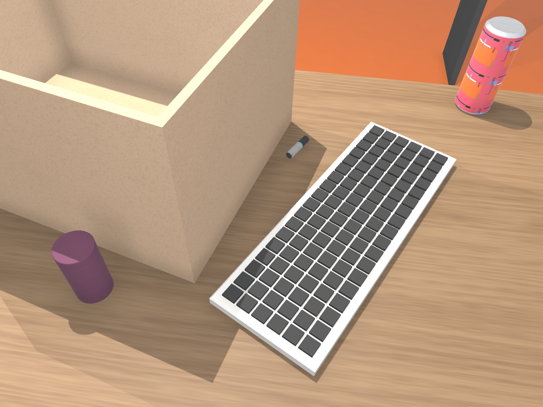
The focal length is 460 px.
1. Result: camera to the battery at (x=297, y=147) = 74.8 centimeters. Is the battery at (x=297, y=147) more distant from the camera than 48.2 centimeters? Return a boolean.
True
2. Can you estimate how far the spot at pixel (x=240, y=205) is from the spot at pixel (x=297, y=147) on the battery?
~14.7 centimeters.
